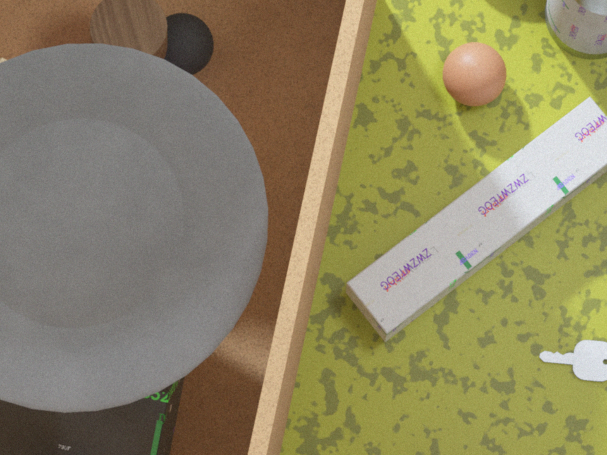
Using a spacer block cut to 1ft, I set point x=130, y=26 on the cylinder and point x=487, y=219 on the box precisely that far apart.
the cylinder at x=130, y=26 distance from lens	6.1ft
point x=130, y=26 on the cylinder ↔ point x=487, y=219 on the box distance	1ft
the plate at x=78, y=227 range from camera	5.6ft
